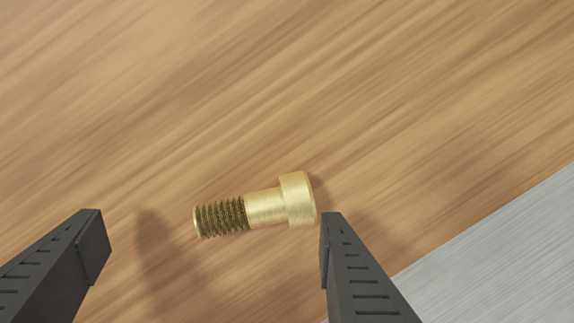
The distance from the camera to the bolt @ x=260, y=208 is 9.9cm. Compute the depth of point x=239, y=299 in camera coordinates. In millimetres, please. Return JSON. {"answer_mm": 119}
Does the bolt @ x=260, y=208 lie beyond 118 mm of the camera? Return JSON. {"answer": false}
